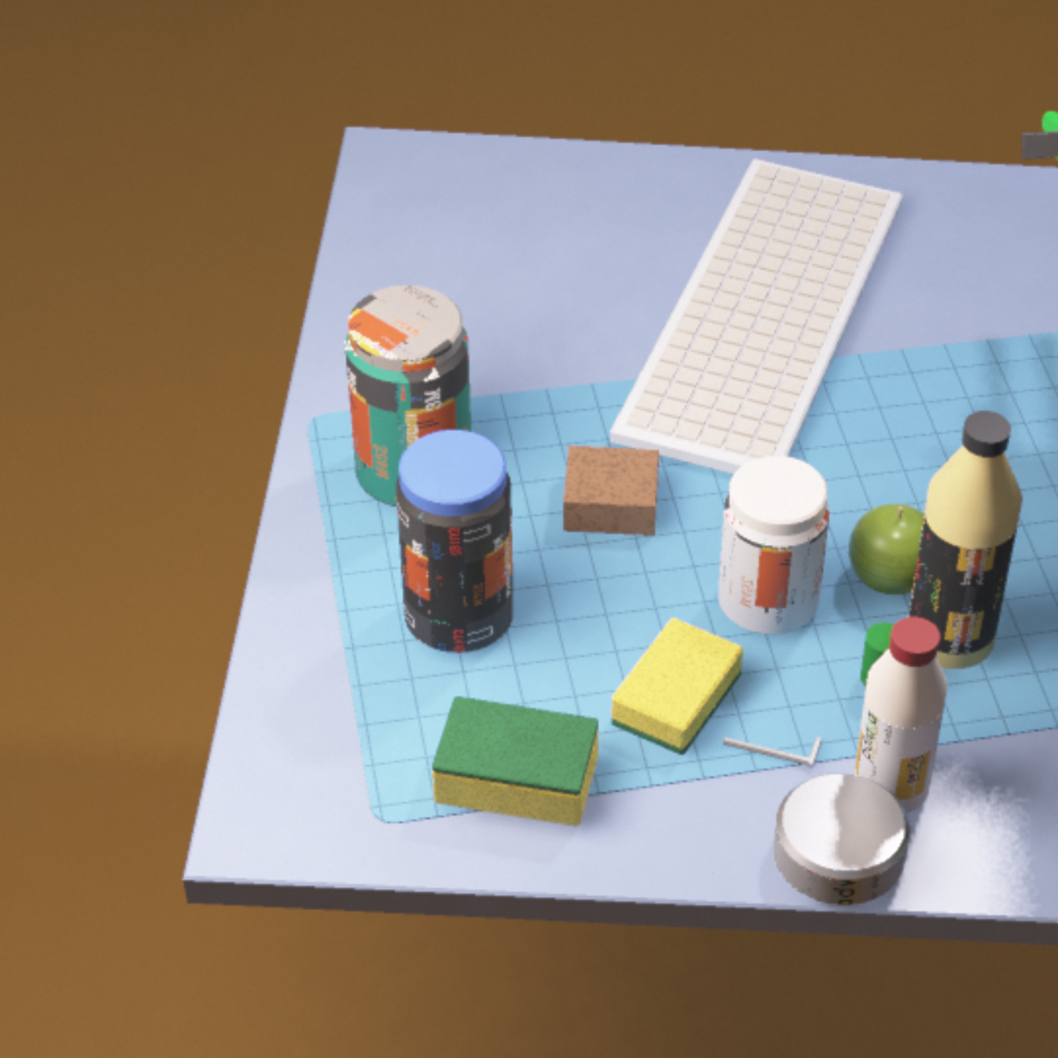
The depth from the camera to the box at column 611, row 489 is 1.7m.
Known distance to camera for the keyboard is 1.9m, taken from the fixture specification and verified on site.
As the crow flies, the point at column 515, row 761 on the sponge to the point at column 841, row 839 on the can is 0.2m.
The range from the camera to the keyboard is 1.9m.
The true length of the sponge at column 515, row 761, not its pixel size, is 0.1m.
